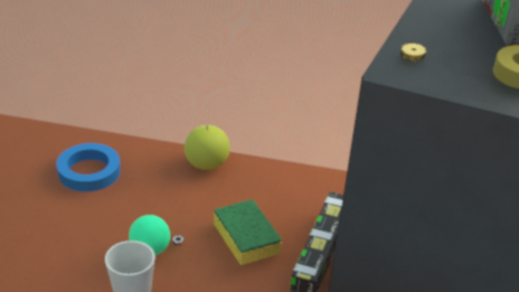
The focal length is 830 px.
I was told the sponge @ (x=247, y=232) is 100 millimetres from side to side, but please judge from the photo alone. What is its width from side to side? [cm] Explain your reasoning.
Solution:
Depth ≈ 135.9 cm
Endpoints: (227, 244), (266, 218)
Size in the image = √((266 − 227)² + (244 − 218)²) = 47 px
Real size = depth × size in the image ÷ focal length = 135.9 × 47 ÷ 830 = 7.7 cm
